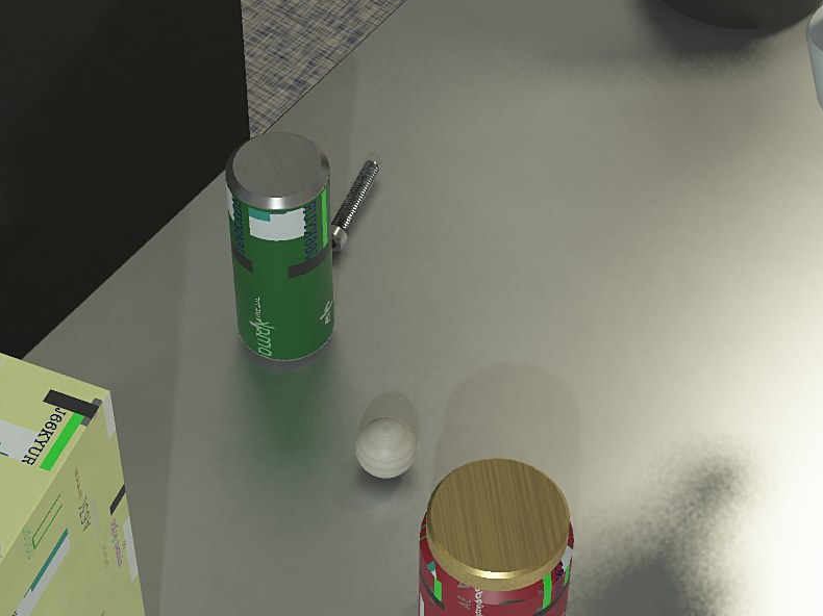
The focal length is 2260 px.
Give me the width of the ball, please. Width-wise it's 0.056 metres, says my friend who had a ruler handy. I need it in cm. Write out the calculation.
True size = 5.6 cm (as stated)
Answer: 5.6 cm
